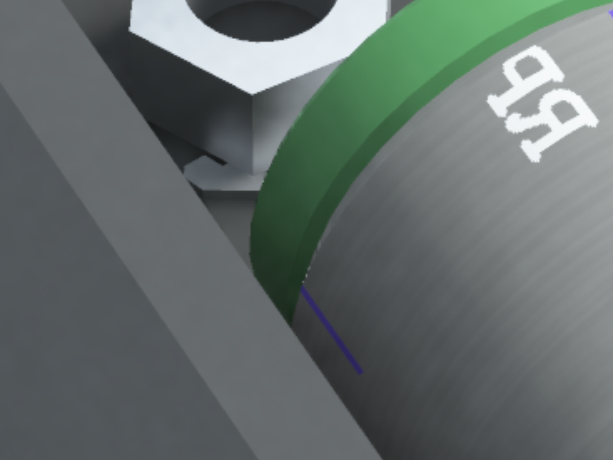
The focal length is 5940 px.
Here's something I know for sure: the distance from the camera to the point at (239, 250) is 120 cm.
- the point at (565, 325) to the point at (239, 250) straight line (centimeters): 16
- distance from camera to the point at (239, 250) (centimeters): 120
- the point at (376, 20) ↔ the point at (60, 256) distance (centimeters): 17
